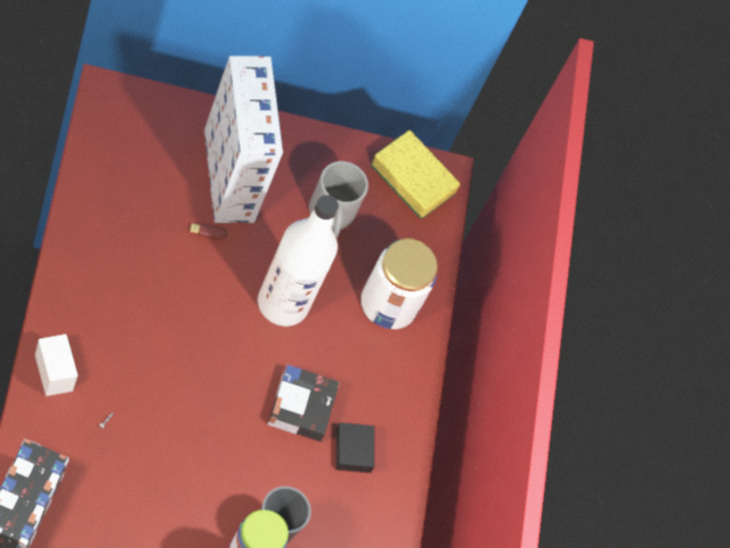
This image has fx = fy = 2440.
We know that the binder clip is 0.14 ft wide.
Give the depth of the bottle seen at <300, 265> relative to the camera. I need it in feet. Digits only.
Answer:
11
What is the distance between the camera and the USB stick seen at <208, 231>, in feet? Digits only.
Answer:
11.6
